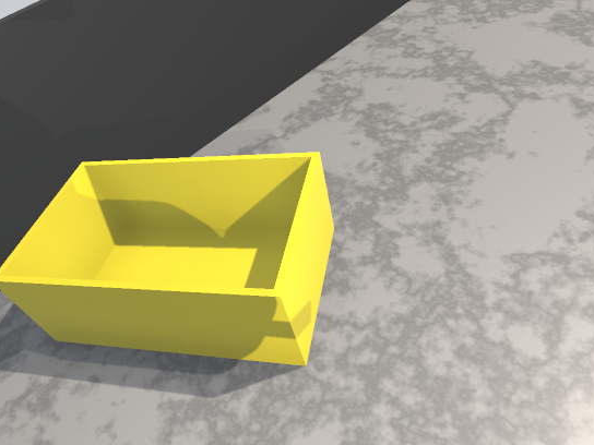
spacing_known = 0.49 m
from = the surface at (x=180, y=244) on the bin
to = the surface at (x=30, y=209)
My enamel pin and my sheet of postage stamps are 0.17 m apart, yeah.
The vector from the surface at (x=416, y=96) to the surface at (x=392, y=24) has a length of 0.179 m.
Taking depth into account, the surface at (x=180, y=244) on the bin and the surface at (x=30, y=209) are 0.49 m apart.
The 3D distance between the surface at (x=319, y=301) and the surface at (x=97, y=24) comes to 0.62 m.
